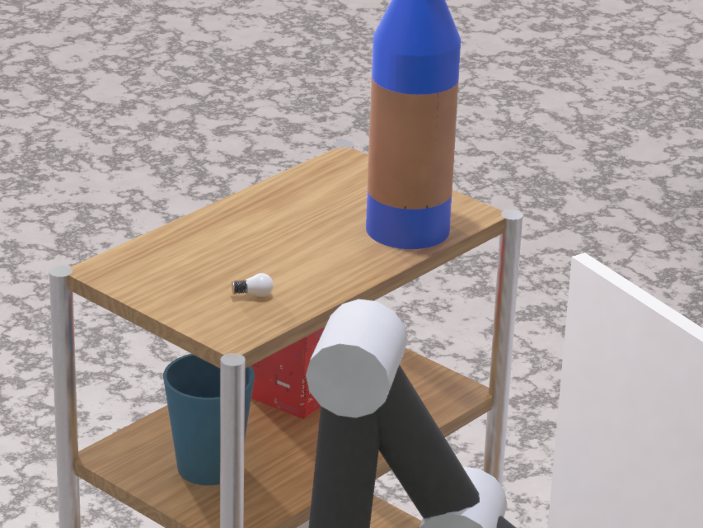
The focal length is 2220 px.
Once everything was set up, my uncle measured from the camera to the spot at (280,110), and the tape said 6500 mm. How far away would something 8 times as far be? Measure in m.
52 metres

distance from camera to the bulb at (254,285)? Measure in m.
approx. 2.28 metres

